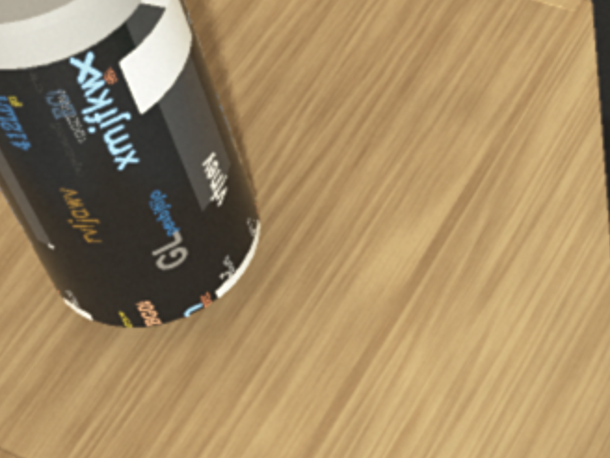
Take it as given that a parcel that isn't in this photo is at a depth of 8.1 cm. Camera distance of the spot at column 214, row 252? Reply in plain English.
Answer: The camera depth at the spot at column 214, row 252 is 46.6 cm.
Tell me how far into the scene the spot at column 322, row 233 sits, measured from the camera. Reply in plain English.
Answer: The spot at column 322, row 233 has a depth from the camera of 49.3 cm.
